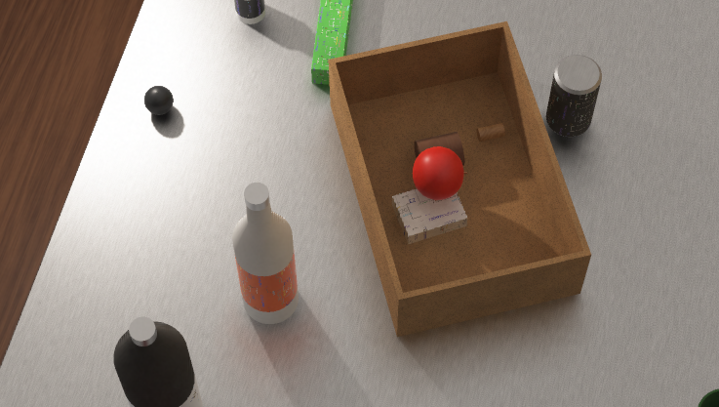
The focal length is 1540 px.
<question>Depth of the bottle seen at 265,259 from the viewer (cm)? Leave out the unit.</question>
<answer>192</answer>
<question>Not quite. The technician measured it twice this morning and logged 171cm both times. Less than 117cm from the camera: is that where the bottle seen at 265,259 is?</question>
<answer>no</answer>
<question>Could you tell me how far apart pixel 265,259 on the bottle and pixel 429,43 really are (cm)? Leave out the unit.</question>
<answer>39</answer>
